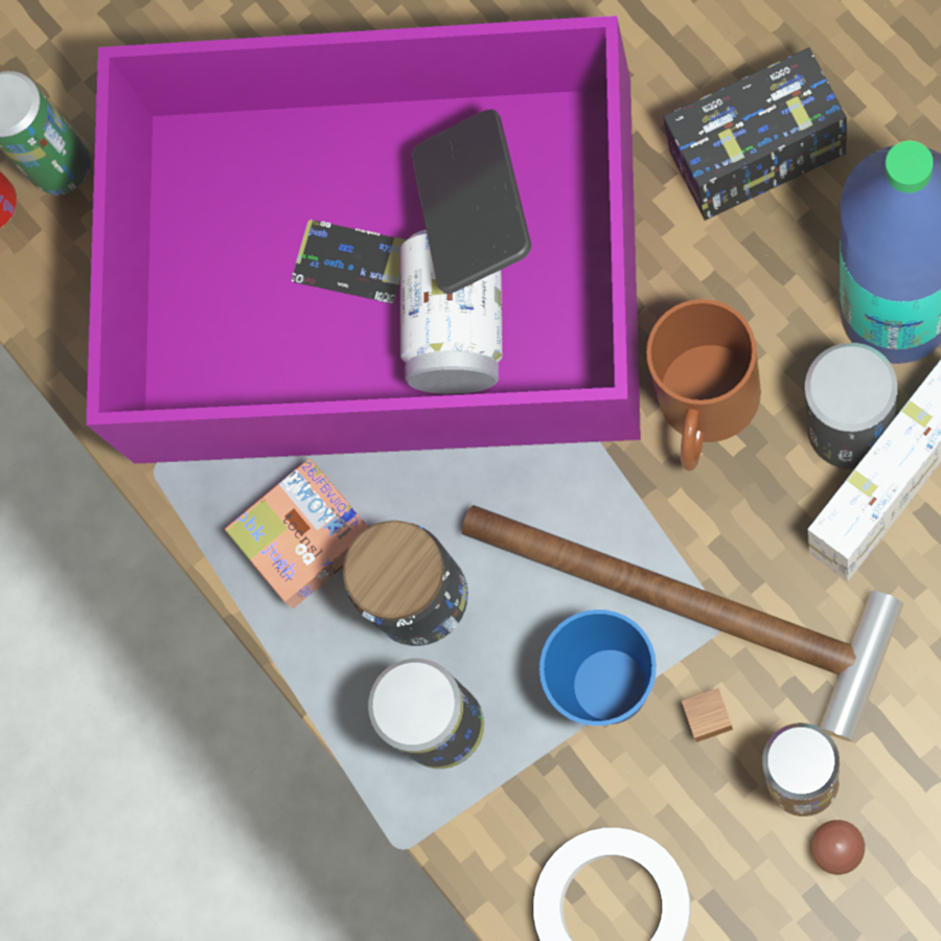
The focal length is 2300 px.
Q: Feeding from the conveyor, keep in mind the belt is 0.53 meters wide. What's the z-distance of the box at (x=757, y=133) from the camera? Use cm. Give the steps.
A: Physical size: about 13.3 cm
Opposite edges: (678, 171), (836, 96)
Size in pixels = sqrt((836 - 678)^2 + (171 - 96)^2) = 175 px
Depth = focal length * physical size / size in pixels = 2300 * 13.3 / 175 = 174.8 cm
